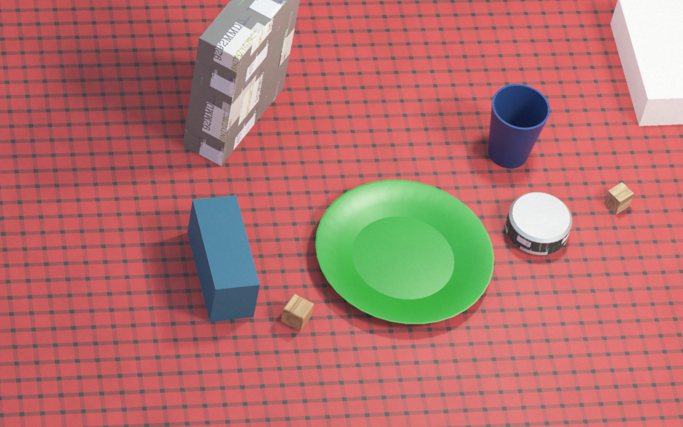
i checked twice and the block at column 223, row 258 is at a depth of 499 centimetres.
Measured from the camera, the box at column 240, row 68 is 504 centimetres away.
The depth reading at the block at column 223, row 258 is 499 centimetres.
